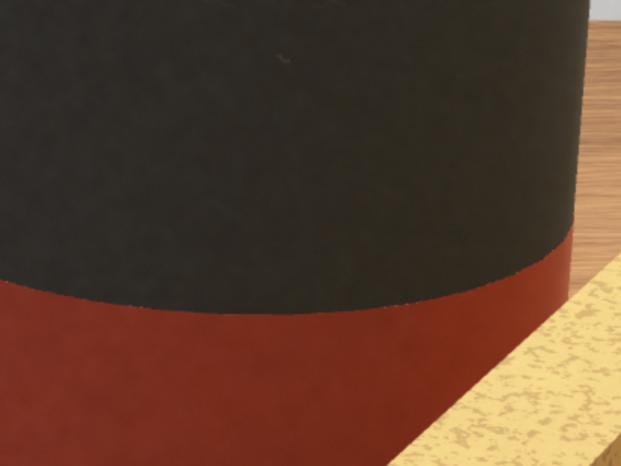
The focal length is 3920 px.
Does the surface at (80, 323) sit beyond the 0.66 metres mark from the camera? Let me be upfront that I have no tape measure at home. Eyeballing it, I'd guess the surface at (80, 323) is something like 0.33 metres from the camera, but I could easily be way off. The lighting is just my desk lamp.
no
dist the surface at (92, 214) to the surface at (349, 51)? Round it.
approx. 0.03 metres
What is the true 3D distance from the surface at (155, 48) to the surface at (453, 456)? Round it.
approx. 0.2 metres
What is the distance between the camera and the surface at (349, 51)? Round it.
approx. 0.44 metres
